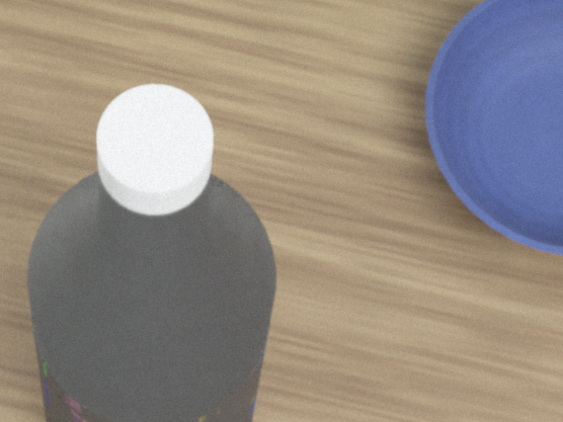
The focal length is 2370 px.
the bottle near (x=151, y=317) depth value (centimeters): 68.1
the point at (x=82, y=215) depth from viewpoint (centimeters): 68.4
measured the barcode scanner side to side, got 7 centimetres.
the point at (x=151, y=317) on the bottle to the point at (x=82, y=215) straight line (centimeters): 3.6
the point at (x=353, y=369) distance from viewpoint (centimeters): 90.8
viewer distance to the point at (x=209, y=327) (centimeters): 69.3
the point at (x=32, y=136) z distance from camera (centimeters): 93.2
